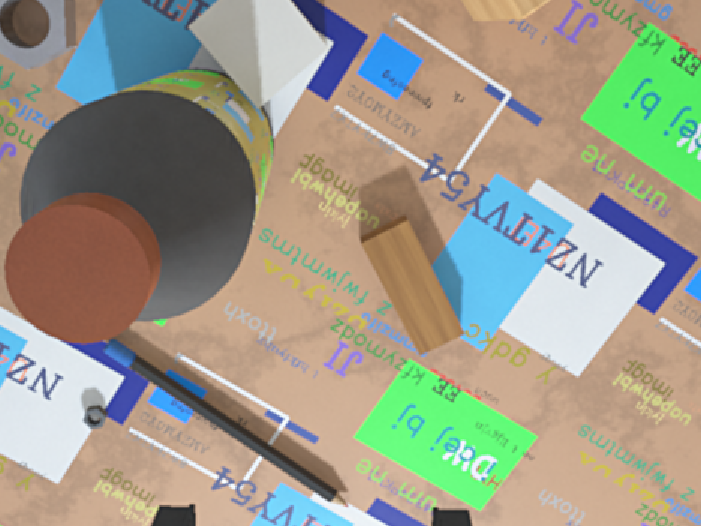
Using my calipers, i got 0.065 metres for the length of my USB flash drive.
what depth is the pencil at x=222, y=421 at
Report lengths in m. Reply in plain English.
It's about 0.401 metres away.

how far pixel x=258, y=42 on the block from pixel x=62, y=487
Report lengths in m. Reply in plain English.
About 0.24 metres.

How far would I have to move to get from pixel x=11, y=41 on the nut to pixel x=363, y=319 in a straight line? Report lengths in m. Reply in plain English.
I'd say 0.192 metres.

